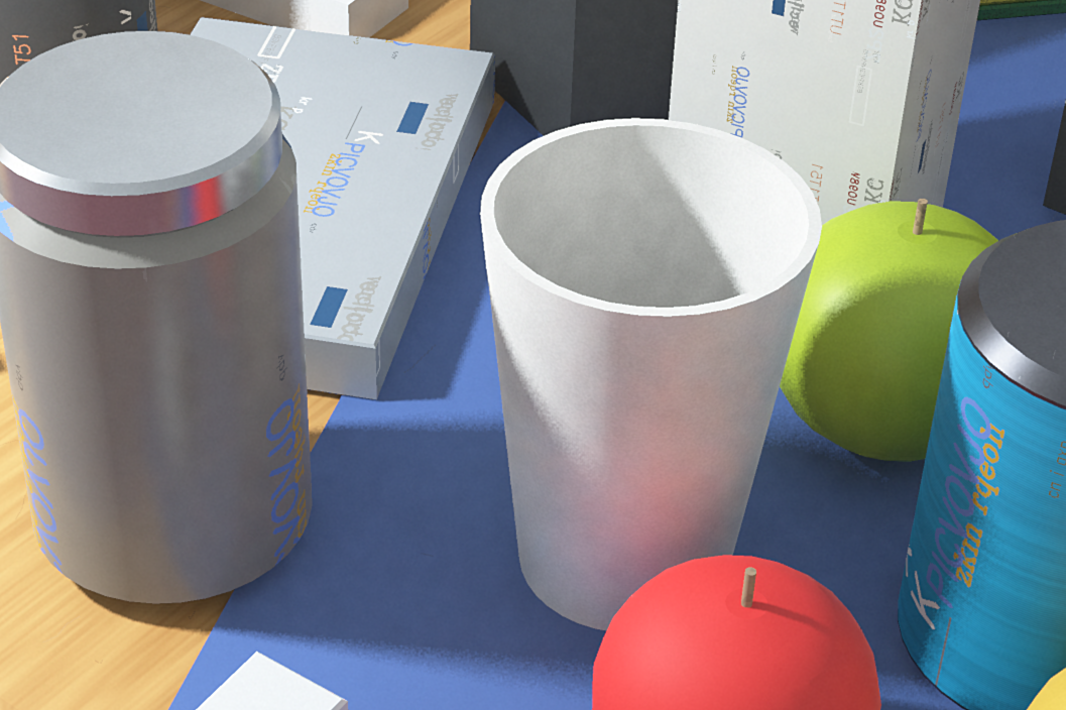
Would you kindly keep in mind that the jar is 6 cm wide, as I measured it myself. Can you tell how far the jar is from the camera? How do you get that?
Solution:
Real size: about 6.0 cm (your figure)
Opposite edges: (3, 338), (302, 295)
Size in pixels = sqrt((302 - 3)^2 + (338 - 295)^2) = 302 px
Focal length: about 2170 px
Distance = focal length * real size / size in pixels = 2170 * 6.0 / 302 = 43.1 cm
